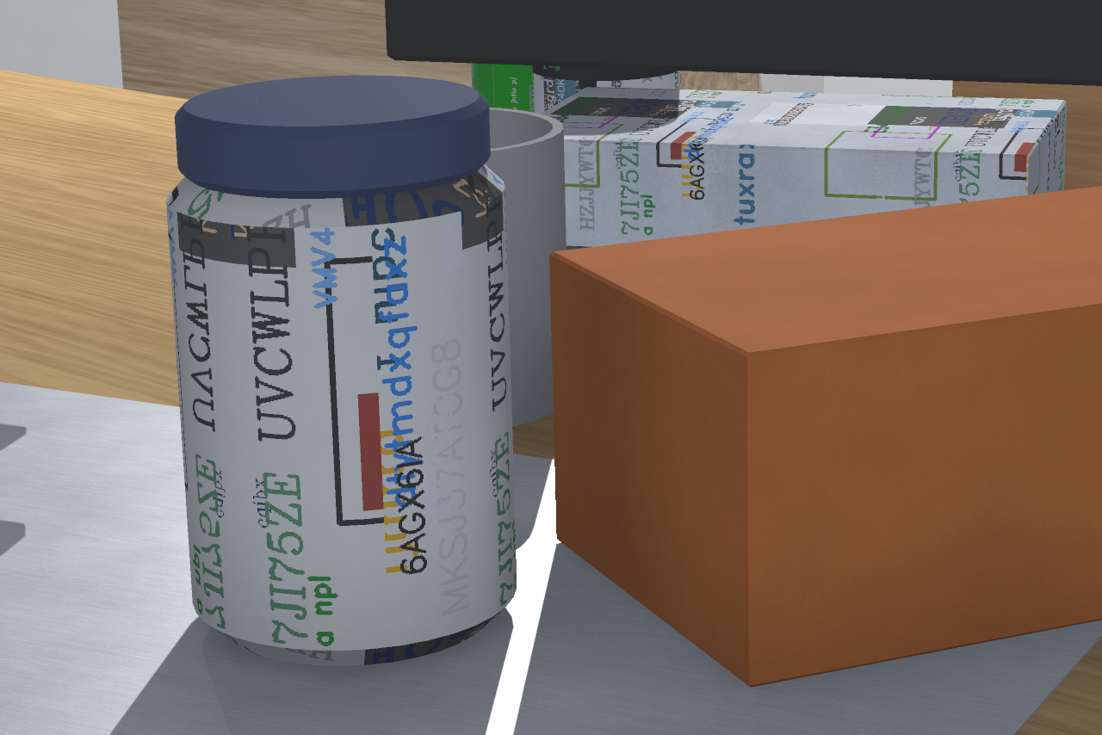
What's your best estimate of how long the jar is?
About 5.1 in.
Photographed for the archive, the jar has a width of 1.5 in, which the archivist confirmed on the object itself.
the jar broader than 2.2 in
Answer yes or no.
No.
